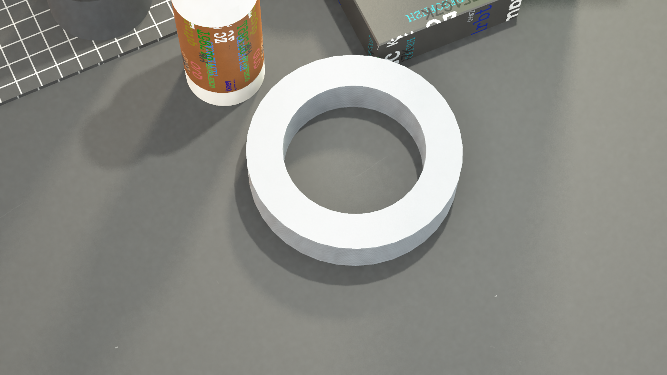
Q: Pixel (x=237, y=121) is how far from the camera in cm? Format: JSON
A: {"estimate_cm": 68.8}
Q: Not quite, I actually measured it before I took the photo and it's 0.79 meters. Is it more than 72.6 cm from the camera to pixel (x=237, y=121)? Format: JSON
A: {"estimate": true}
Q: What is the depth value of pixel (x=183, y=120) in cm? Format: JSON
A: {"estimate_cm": 79}
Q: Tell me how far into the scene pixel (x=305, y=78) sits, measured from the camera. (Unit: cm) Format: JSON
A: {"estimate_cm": 77.2}
